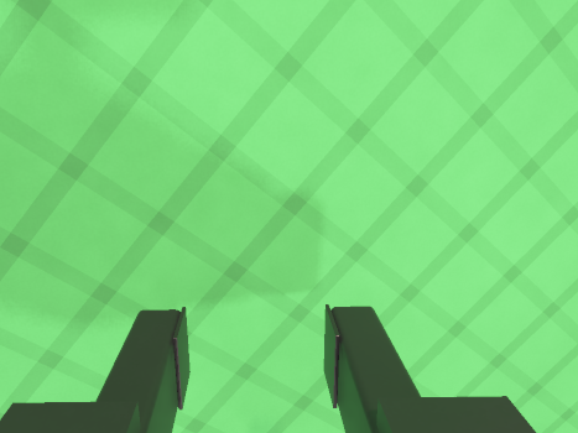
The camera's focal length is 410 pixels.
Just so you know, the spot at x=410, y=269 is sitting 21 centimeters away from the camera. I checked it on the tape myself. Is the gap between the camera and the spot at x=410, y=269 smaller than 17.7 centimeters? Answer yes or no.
No.
